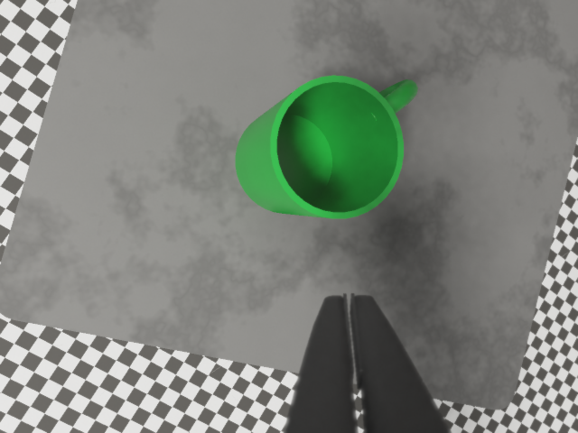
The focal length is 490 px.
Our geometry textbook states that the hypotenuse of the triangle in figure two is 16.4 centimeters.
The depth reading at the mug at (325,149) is 31.7 centimeters.
